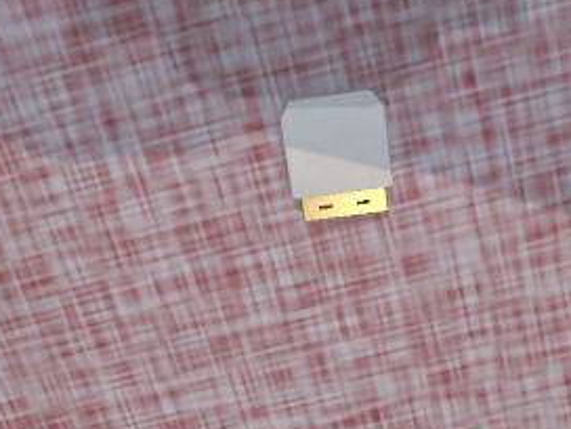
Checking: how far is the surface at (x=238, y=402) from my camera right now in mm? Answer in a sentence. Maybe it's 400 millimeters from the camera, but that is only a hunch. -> The camera is 384 millimeters from the surface at (x=238, y=402).
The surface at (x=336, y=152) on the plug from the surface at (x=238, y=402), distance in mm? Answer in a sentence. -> My estimate is 118 millimeters.
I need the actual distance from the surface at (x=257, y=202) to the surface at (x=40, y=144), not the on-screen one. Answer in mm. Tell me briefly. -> Estimated: 85 millimeters.
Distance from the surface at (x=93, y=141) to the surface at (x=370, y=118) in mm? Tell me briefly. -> Roughly 106 millimeters.
